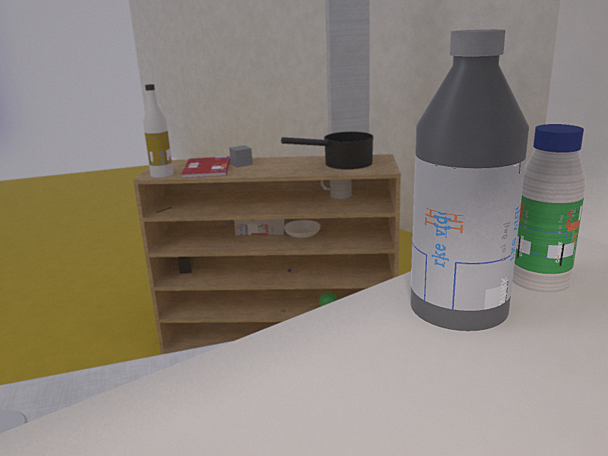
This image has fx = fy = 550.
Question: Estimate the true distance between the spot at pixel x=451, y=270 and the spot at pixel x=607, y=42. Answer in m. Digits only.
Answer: 0.24

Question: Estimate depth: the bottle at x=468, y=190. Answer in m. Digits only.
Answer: 0.318

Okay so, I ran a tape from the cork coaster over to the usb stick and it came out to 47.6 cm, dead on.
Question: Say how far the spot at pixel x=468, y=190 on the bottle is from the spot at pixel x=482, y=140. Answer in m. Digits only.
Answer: 0.03

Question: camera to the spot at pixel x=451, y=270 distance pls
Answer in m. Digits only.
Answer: 0.339

